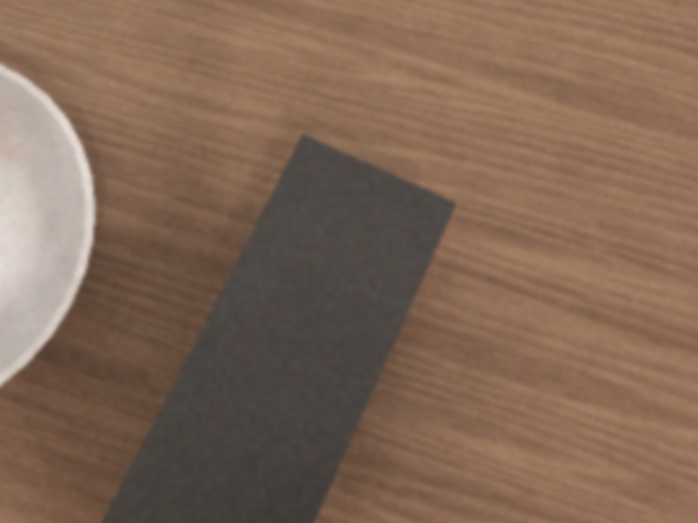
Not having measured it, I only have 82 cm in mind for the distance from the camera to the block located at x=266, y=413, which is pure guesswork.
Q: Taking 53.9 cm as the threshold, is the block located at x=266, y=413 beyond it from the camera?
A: No.
